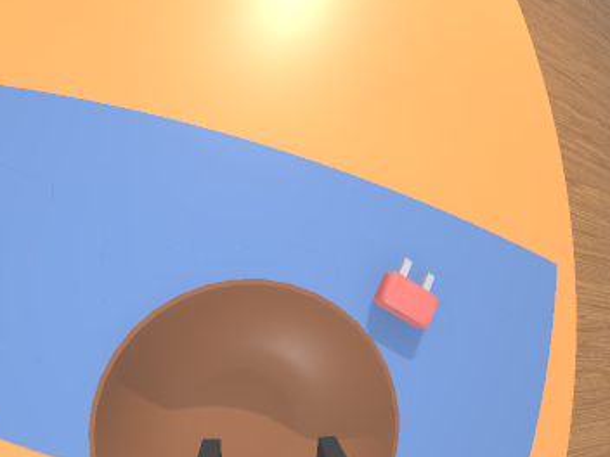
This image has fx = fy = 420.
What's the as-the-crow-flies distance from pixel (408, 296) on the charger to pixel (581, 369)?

1.453 m

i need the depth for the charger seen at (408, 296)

0.287 m

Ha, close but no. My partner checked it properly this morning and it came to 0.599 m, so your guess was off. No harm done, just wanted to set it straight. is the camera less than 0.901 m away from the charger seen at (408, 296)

yes

